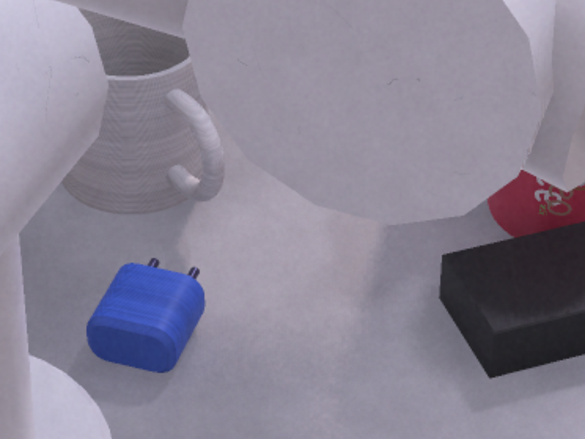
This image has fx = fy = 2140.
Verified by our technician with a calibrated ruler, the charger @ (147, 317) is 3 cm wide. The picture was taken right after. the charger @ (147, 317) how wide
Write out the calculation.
Real size: about 3.0 cm, as given
Answer: 3.0 cm
